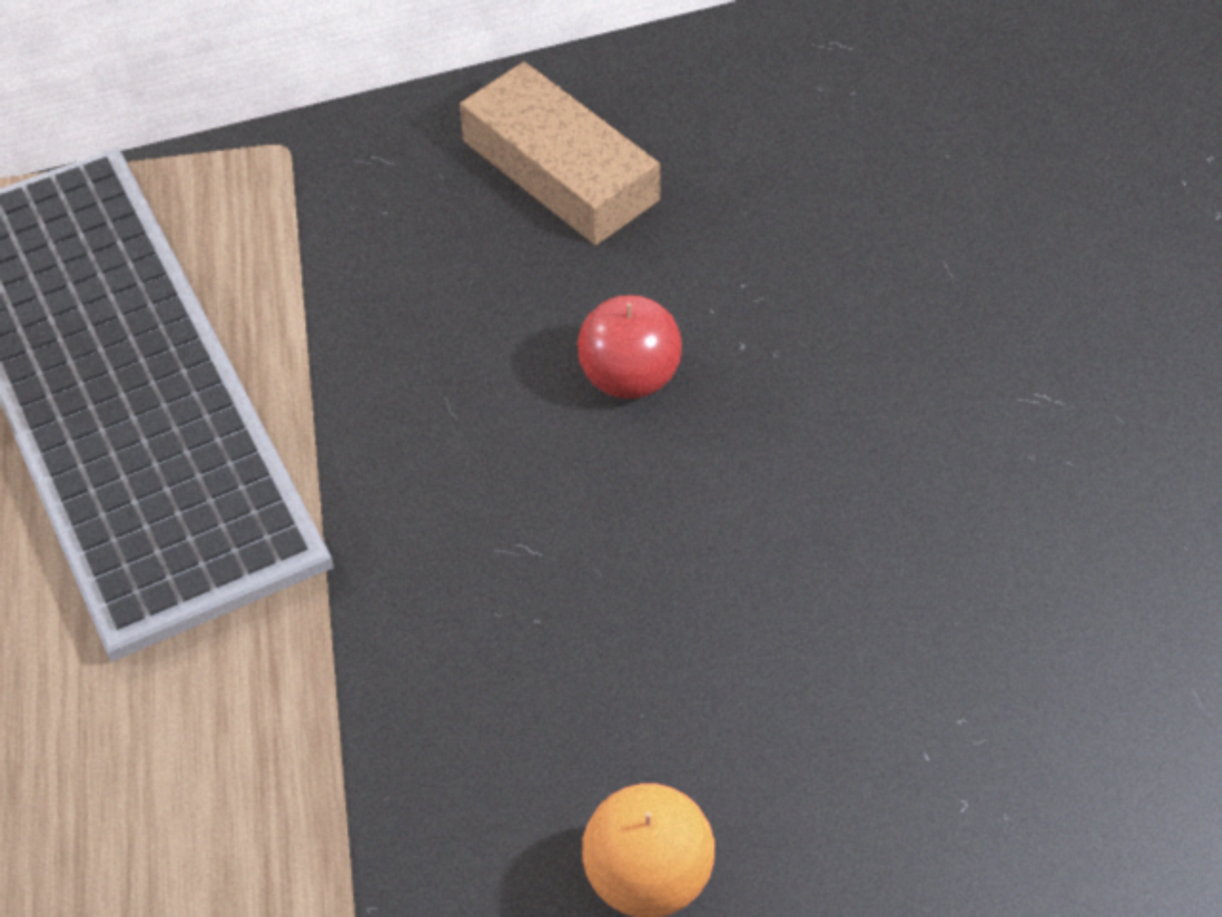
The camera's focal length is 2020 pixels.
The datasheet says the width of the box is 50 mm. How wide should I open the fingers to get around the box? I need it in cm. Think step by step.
Actual size = 5.0 cm (as stated)
There's nothing to calculate: the width is 5.0 cm.
